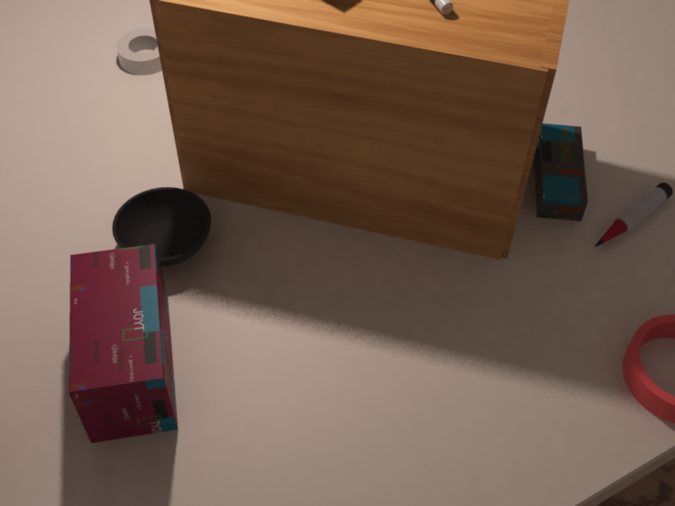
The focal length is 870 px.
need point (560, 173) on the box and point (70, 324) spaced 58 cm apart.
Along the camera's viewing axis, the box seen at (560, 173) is 82 cm out.
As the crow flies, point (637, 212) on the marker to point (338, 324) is 30 cm.
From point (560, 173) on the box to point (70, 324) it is 46 cm.
